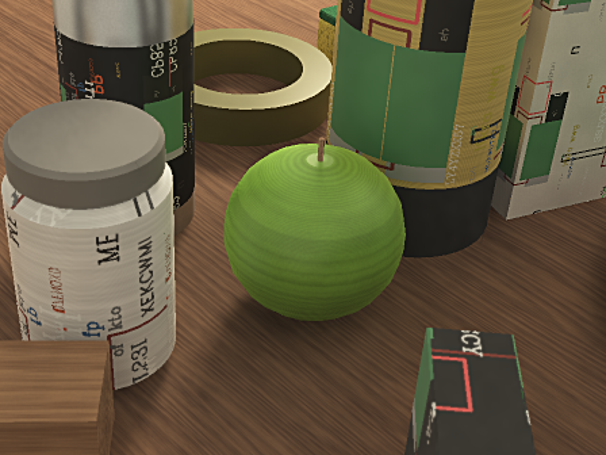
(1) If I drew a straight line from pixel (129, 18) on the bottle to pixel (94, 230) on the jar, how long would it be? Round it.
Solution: 0.11 meters or so.
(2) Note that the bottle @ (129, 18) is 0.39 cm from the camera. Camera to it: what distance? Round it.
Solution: 0.39 cm can't be right. It looks like about 0.39 meters.
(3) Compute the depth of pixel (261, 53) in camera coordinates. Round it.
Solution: It's 0.6 meters away.
